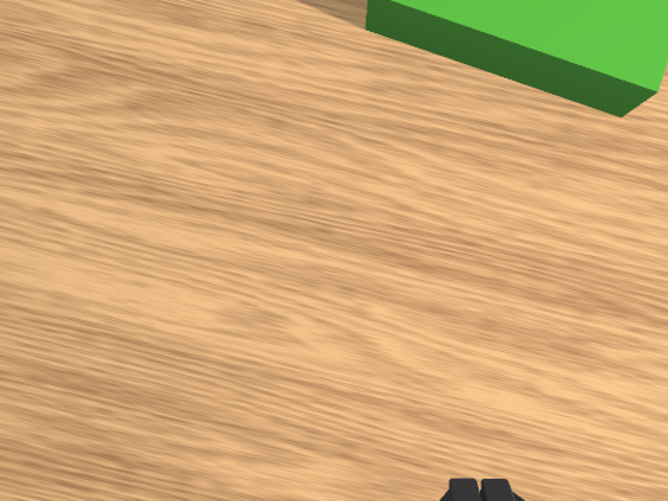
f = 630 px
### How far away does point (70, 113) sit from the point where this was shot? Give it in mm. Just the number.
275

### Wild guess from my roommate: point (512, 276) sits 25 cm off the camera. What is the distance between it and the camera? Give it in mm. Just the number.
266

